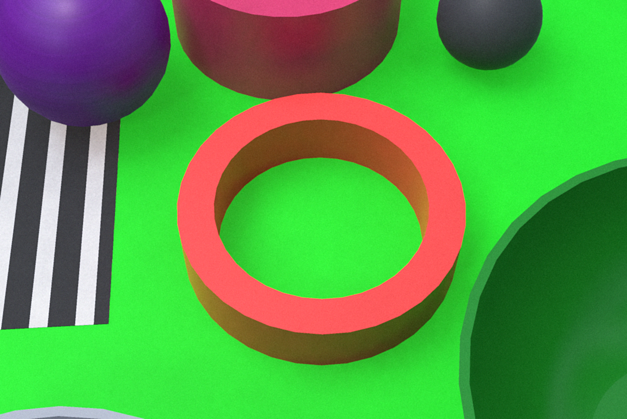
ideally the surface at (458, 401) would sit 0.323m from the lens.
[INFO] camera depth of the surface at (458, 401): 0.33m
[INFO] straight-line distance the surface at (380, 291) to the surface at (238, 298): 0.047m
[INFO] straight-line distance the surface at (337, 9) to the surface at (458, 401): 0.149m
